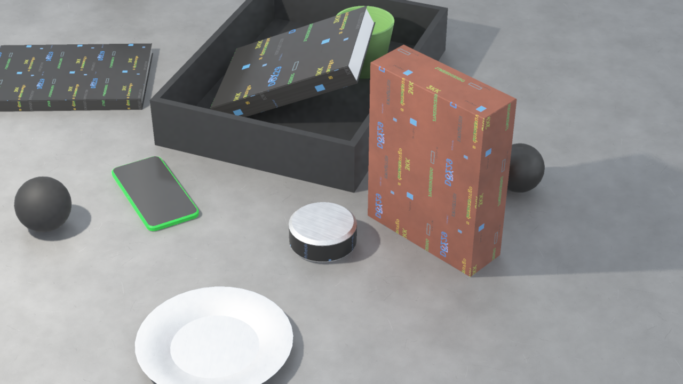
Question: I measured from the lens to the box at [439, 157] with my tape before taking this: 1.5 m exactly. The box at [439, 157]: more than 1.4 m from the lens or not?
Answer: yes

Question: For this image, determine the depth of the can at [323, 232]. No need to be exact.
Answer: 1.6 m from the camera.

